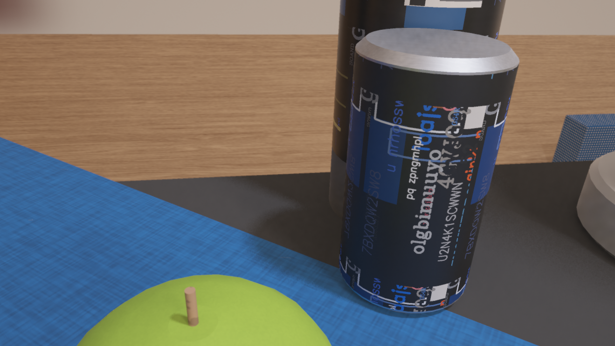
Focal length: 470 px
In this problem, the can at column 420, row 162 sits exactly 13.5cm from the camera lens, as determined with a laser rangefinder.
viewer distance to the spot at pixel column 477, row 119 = 13cm
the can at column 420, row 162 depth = 13.5cm
